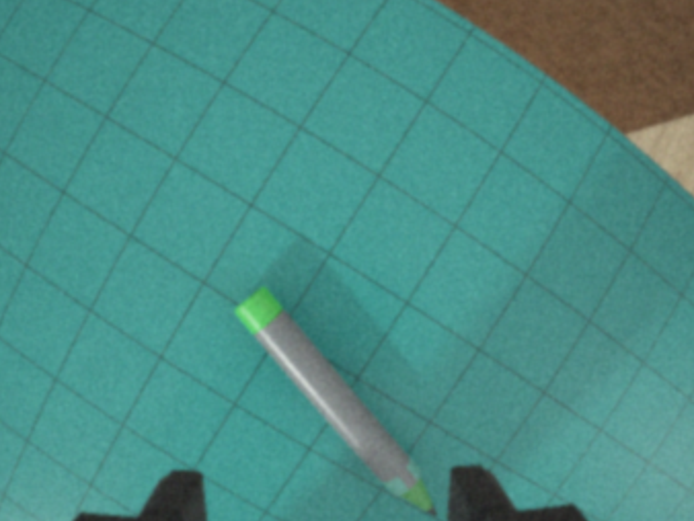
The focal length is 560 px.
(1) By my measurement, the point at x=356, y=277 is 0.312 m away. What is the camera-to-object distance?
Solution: 0.312 m.
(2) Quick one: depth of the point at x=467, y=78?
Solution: About 0.309 m.
